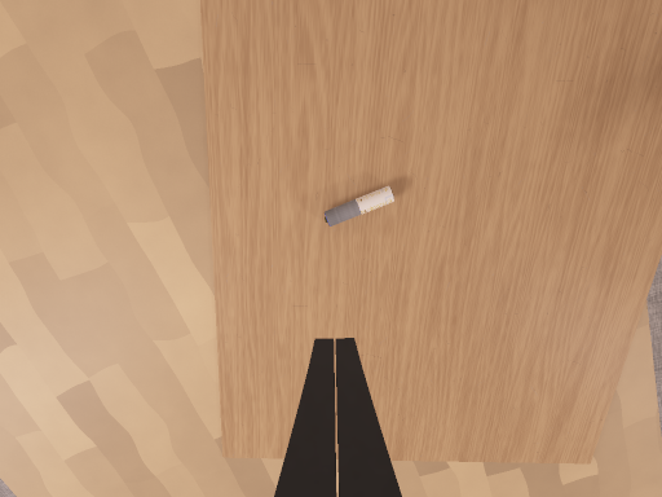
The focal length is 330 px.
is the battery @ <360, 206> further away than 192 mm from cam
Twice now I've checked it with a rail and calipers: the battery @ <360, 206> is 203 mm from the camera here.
yep
